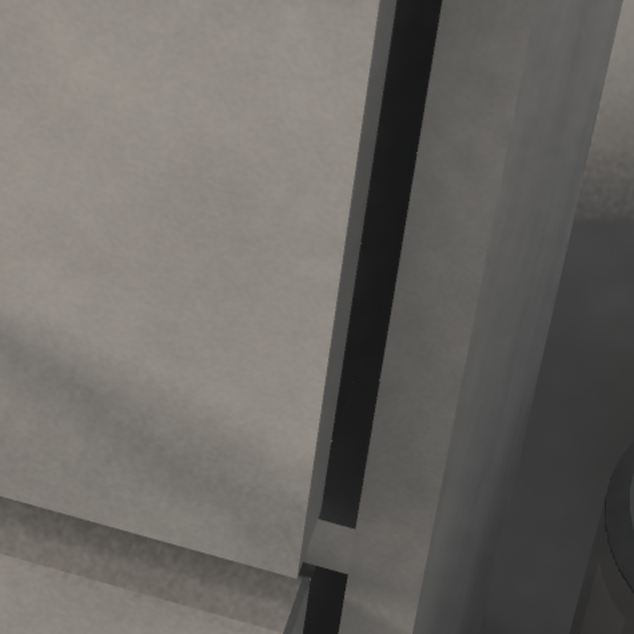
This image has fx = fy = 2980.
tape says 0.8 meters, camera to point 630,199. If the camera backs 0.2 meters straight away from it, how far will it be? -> 1 meter
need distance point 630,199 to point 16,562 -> about 0.417 meters
